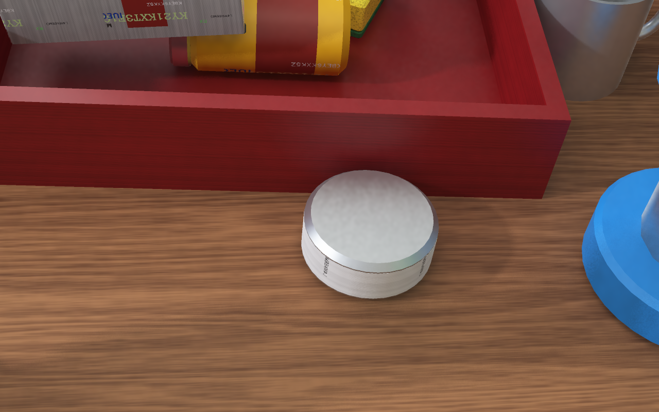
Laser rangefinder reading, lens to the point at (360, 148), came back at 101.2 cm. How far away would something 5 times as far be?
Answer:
That comes to 506 cm.
